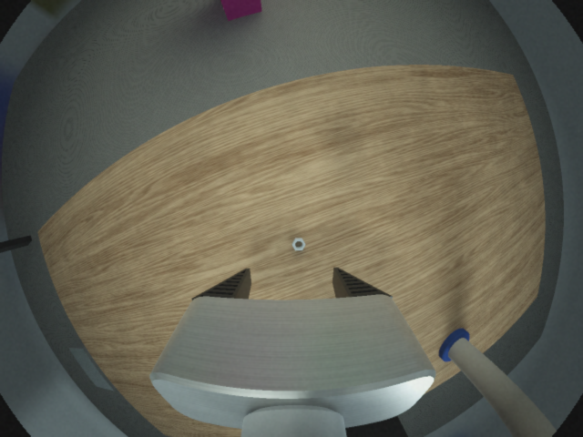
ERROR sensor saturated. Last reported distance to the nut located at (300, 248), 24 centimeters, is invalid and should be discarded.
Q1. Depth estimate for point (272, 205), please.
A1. approximately 29 centimeters

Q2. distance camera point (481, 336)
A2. approximately 34.6 centimeters

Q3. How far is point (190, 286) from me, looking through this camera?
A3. approximately 29.8 centimeters

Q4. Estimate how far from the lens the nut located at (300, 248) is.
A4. approximately 29.1 centimeters

